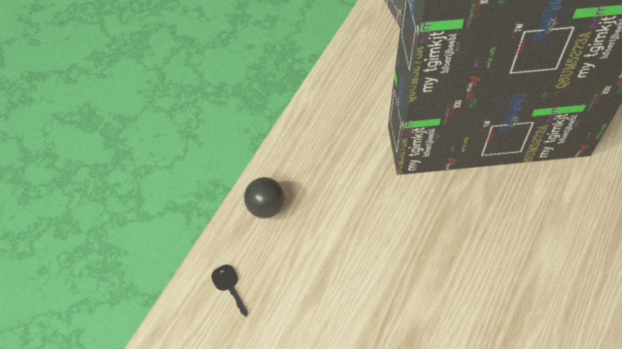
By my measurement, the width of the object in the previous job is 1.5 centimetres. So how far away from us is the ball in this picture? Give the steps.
Real size: about 3.8 cm
Endpoints: (244, 197), (284, 197)
Size in the image = 284 - 244 = 40 px
Focal length: about 740 px
Depth = focal length * real size / size in the image = 740 * 3.8 / 40 = 70.3 cm
